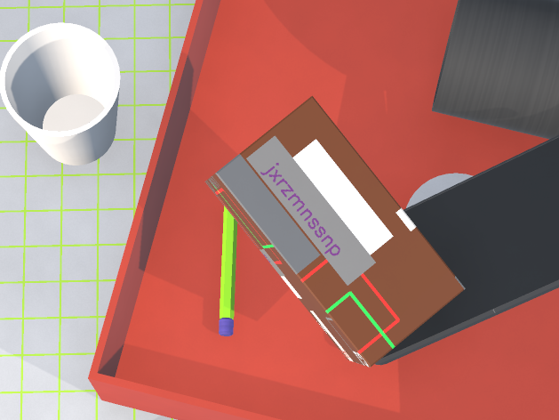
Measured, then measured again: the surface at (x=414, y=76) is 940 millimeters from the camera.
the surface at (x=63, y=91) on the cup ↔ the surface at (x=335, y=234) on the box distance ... 220 millimeters
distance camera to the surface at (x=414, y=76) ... 940 millimeters
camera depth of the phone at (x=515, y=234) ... 853 millimeters
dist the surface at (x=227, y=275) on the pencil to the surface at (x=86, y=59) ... 143 millimeters
